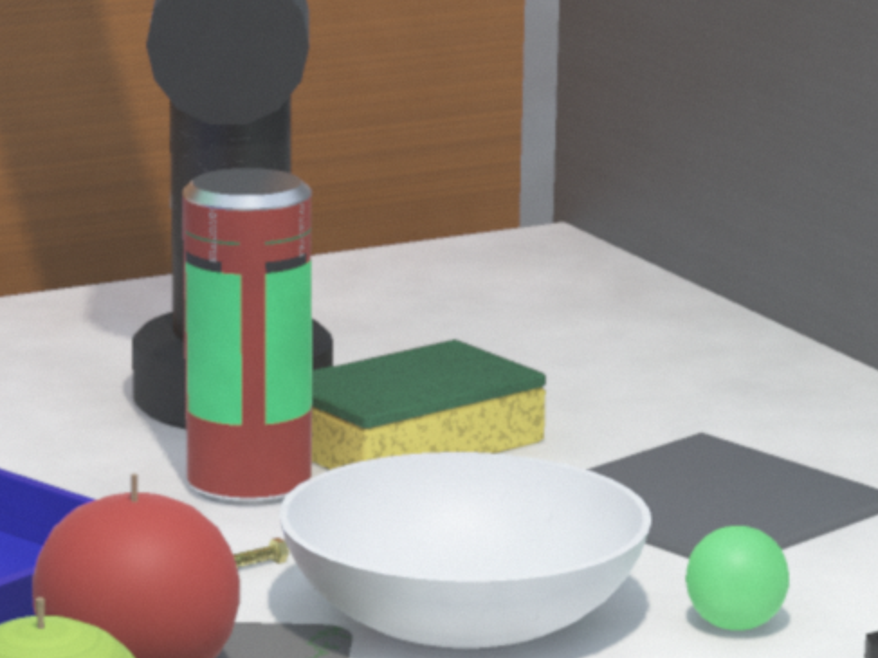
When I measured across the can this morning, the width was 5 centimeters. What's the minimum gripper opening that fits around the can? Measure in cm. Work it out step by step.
Real span ~ 5.0 cm (your figure)
So the width is 5.0 cm.
